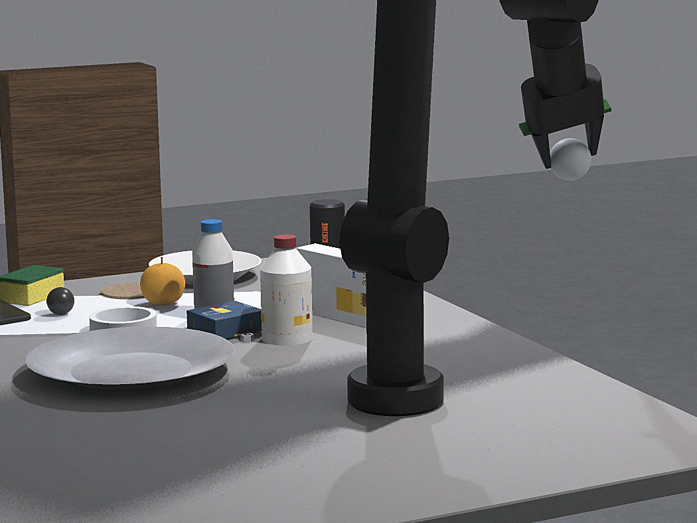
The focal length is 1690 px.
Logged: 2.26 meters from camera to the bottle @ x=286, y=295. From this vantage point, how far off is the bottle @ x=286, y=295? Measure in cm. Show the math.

Distance from the camera ≈ 226.0 cm (given)
No estimate is needed, so the answer is 226.0 cm.
